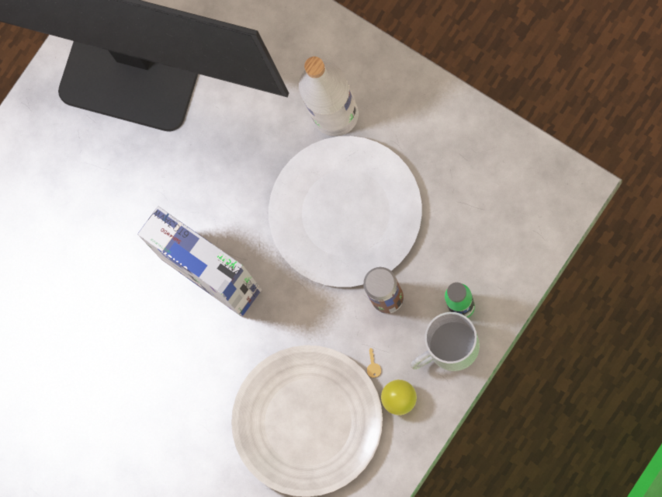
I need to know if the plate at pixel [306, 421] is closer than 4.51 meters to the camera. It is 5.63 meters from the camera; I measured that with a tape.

no

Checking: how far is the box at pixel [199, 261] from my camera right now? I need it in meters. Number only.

5.43

